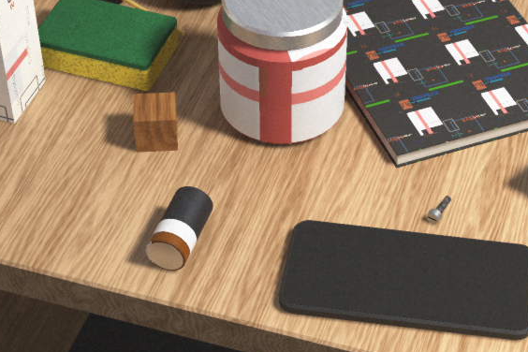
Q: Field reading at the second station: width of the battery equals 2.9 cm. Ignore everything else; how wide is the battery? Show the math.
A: Actual size ≈ 2.9 cm (given)
No estimate is needed, so the answer is 2.9 cm.
